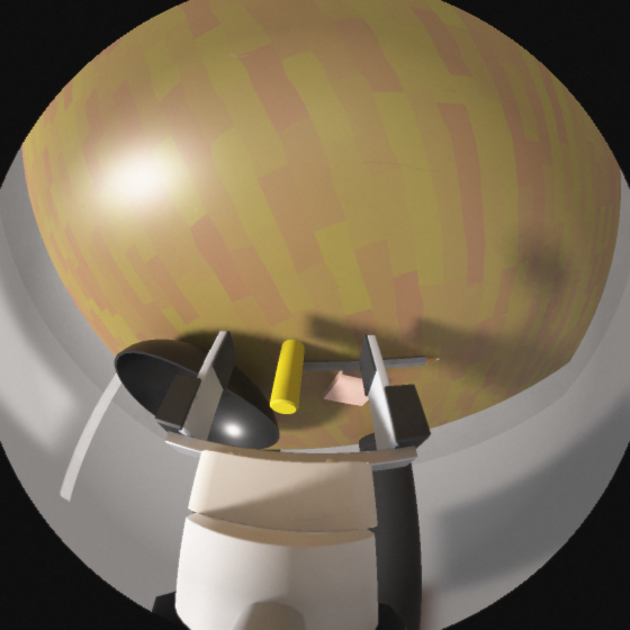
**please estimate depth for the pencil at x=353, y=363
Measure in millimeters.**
around 177 millimeters

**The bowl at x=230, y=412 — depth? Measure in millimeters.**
around 240 millimeters

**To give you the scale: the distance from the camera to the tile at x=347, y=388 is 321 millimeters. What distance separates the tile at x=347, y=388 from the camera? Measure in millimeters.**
321 millimeters

